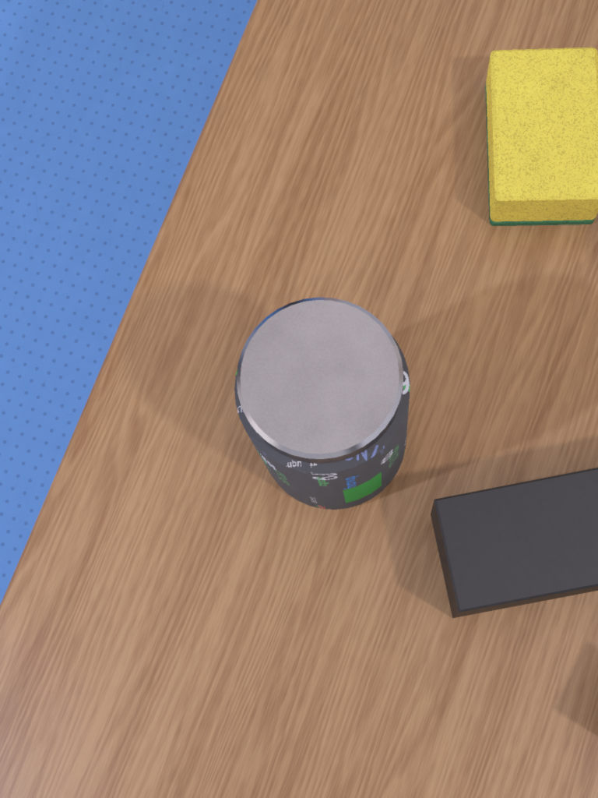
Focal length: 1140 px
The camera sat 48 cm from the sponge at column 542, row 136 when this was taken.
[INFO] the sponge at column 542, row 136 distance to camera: 48 cm
